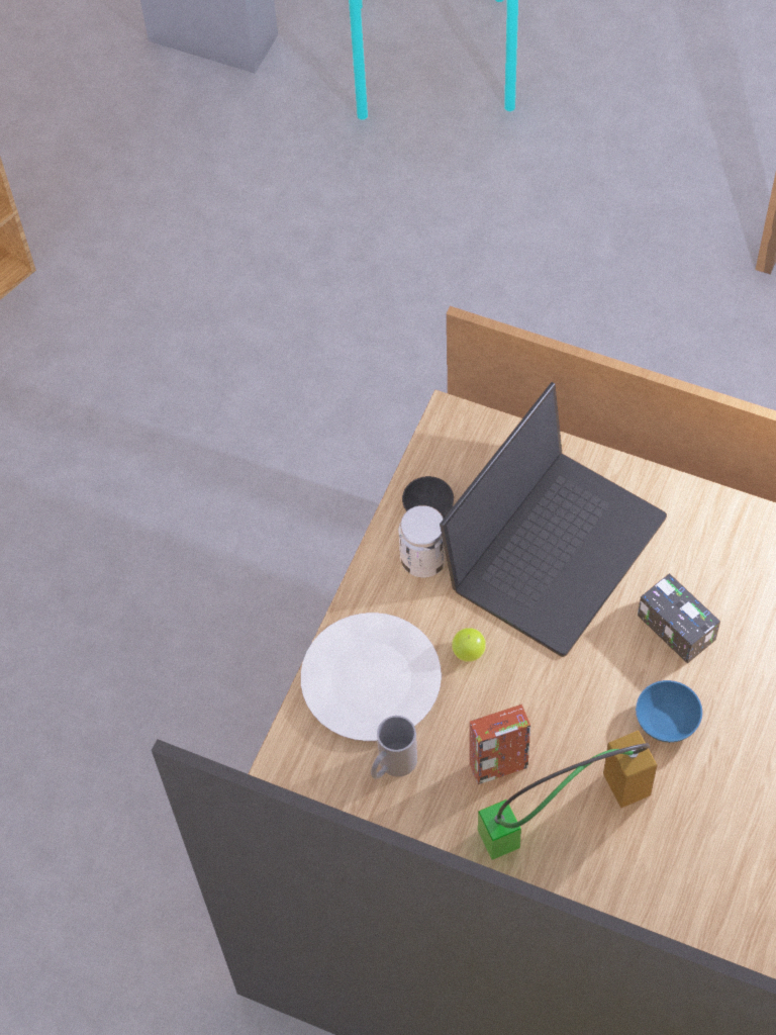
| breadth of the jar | 0.08m. |
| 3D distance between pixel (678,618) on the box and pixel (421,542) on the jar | 0.47m. |
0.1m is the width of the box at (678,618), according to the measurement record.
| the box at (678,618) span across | 0.1m. |
